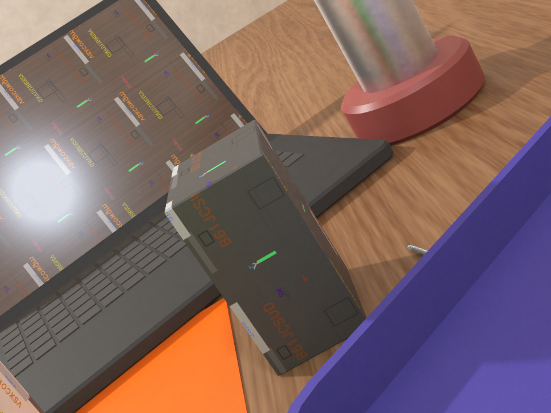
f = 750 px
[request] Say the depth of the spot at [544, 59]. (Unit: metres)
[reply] 0.516
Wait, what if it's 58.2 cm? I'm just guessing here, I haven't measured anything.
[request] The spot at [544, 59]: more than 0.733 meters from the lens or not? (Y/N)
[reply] N.
